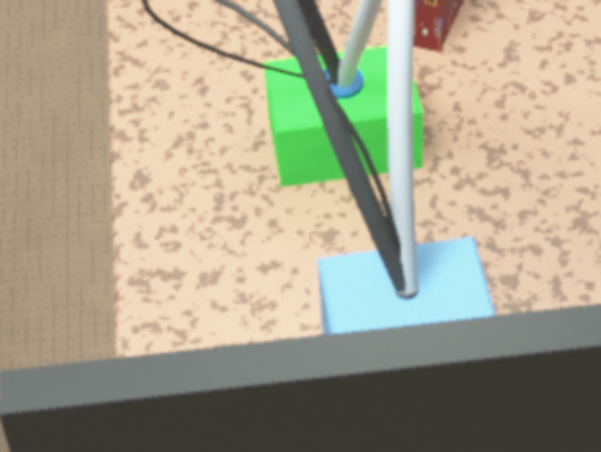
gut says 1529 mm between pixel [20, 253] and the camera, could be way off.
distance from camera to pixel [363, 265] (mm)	912
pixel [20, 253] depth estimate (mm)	2308
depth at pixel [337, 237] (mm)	1097
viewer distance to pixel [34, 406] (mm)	643
